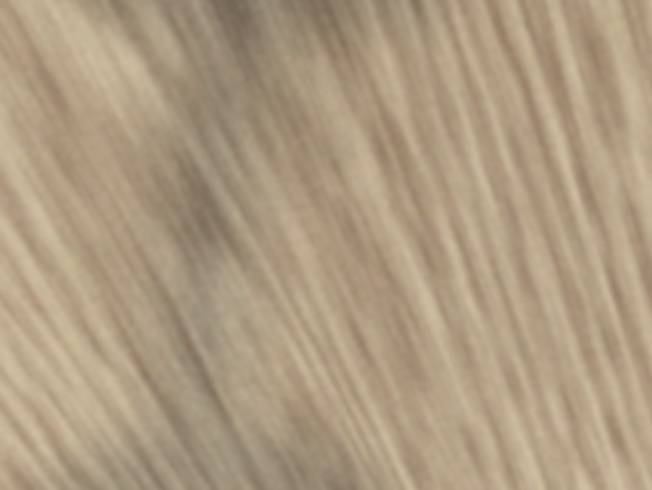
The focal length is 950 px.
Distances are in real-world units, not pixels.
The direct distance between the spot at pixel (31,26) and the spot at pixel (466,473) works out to 4.3 inches.
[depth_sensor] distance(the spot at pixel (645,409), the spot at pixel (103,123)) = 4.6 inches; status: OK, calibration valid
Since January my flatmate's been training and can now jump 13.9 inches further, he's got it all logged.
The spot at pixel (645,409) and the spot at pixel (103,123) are 4.6 inches apart.
